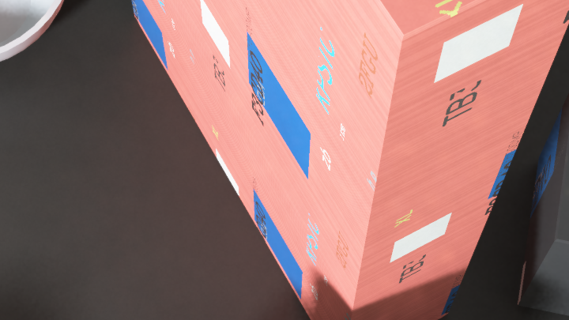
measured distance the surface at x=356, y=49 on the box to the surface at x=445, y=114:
35 mm
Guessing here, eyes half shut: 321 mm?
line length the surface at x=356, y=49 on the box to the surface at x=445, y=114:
35 mm
